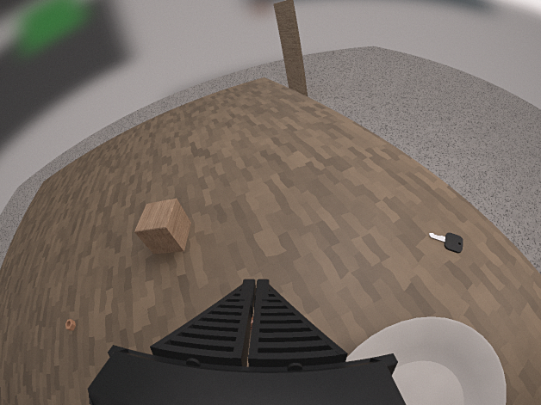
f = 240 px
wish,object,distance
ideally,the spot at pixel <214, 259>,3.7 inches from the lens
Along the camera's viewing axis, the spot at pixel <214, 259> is 11.4 inches out.
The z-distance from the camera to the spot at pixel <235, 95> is 29.8 inches.
